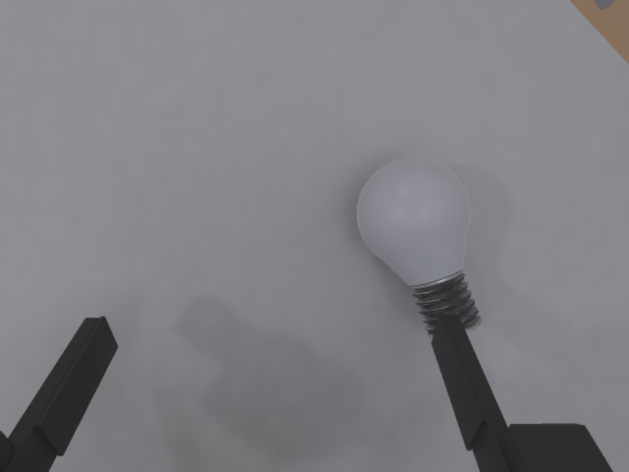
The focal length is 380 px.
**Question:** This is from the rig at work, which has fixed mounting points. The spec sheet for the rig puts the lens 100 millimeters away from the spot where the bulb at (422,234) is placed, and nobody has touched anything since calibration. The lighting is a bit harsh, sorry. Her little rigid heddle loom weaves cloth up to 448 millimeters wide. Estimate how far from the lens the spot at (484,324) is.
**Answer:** 131 millimeters

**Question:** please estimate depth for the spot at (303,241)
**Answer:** 128 millimeters

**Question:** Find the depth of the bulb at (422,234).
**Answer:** 100 millimeters

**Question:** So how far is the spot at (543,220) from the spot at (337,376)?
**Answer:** 91 millimeters

